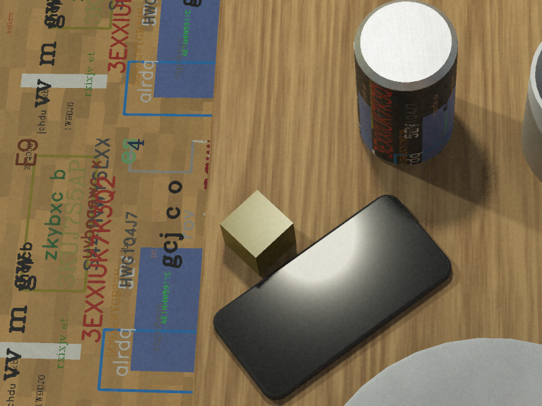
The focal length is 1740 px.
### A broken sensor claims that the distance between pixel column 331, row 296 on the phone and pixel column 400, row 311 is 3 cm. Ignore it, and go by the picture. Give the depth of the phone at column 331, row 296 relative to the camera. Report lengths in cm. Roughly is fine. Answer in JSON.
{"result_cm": 116}

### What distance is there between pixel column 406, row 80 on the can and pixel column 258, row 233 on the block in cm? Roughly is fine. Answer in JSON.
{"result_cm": 15}

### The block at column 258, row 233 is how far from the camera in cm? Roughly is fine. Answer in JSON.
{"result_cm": 115}

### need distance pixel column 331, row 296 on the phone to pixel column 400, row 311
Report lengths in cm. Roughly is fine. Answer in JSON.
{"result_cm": 5}

